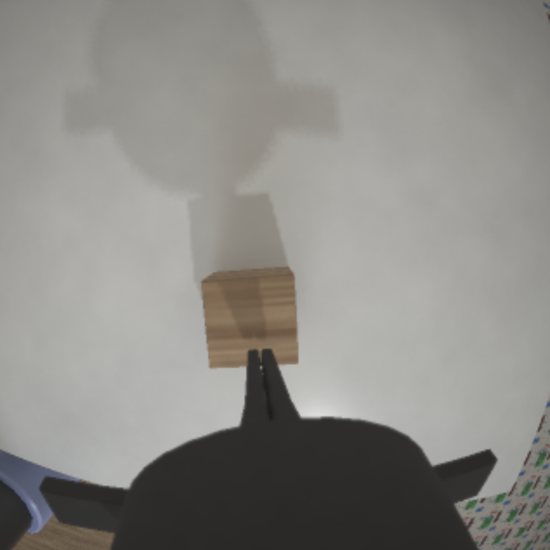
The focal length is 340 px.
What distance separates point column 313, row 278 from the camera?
0.209 metres.
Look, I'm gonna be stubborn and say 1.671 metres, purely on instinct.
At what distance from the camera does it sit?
0.209 metres.
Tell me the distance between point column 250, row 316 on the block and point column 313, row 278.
0.059 metres.
